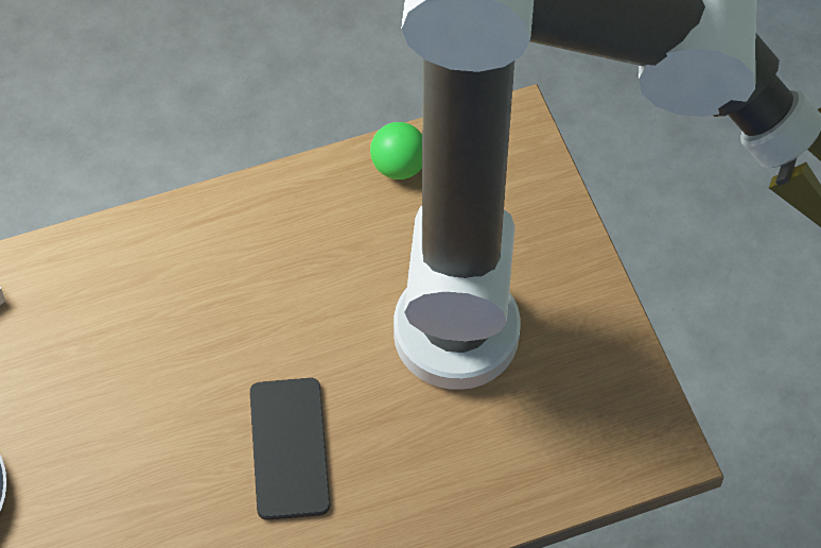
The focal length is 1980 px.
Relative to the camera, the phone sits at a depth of 212 cm.
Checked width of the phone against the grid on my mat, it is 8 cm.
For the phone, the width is 8 cm.
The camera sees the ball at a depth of 238 cm.
